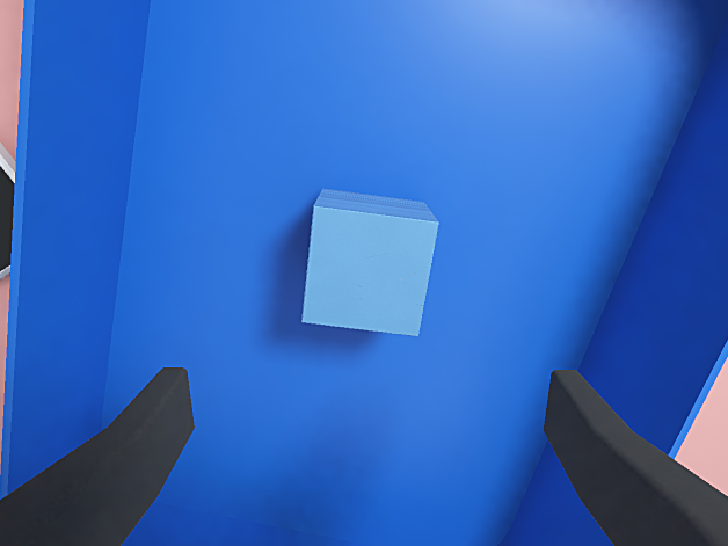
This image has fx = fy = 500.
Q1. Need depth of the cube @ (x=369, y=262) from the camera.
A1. 16.5 cm

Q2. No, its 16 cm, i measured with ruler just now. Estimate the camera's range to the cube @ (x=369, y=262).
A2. 16 cm

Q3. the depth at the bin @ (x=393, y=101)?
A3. 18.3 cm

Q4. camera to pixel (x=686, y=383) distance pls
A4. 15.4 cm

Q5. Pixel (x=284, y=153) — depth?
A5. 18.8 cm

